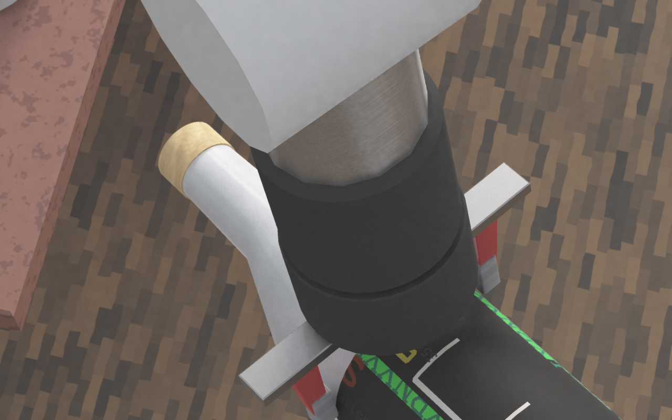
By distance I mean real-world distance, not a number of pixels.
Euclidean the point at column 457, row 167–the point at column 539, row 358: 107.7 centimetres
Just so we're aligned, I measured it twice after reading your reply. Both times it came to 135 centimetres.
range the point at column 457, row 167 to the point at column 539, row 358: 135 centimetres
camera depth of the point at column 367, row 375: 92.7 centimetres
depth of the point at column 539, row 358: 92.1 centimetres
